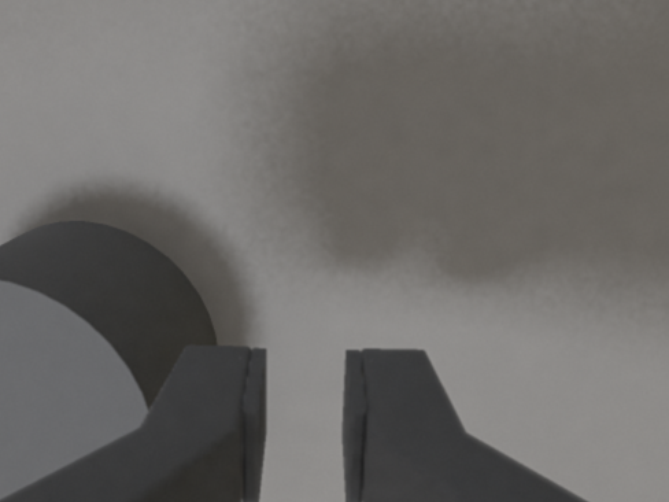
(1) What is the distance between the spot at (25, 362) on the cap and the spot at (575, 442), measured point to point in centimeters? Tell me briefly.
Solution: About 9.8 centimeters apart.
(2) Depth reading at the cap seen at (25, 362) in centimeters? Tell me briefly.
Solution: About 11.8 centimeters from the camera.
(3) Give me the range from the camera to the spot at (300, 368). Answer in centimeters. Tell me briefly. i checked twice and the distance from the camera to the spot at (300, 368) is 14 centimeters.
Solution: 14 centimeters from the camera.
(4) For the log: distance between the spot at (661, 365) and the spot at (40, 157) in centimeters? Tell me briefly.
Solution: I get 11.5 centimeters.
